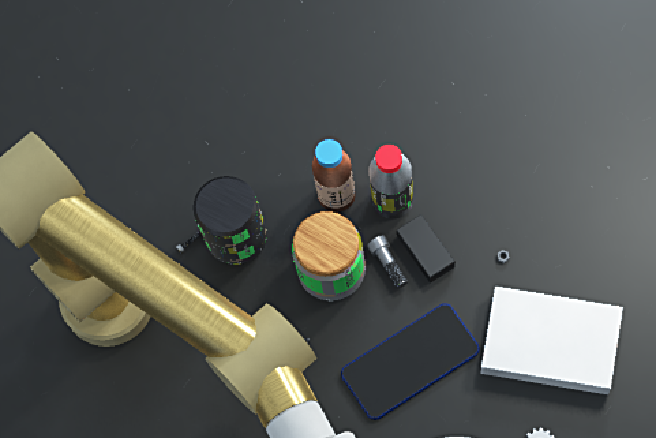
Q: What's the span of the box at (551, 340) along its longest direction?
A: ~0.15 m
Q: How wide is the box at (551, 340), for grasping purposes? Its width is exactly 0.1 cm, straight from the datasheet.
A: I think there's been a mix-up: it looks like 0.1 m, not 0.1 cm.
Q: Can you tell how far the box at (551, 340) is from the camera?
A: ~1.9 m
